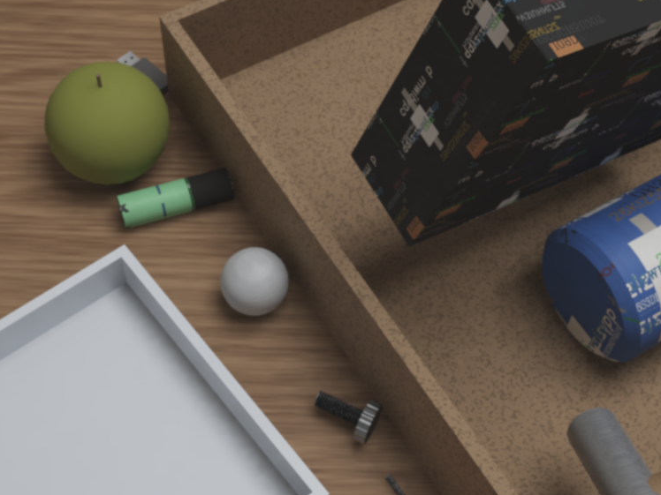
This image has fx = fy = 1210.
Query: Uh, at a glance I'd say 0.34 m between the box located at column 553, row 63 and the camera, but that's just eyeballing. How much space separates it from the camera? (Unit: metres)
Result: Roughly 0.507 m.
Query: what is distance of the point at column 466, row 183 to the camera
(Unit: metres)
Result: Its depth is about 0.591 m.
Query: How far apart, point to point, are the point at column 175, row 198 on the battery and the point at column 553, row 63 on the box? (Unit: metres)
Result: Just about 0.302 m.
